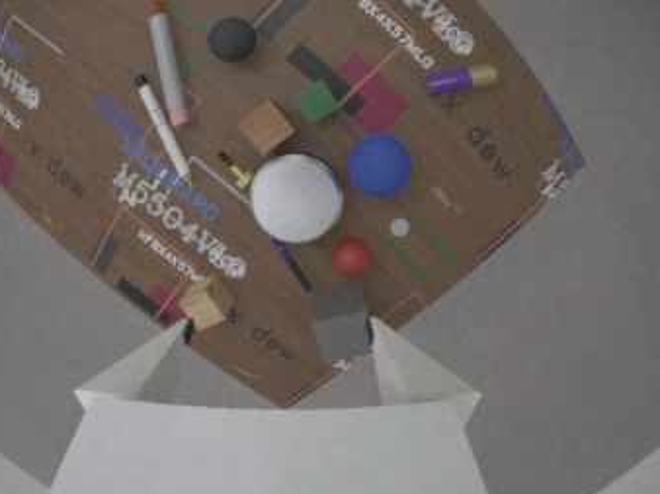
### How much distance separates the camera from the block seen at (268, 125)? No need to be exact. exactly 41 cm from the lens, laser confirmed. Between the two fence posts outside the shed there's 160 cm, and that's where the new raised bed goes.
41 cm

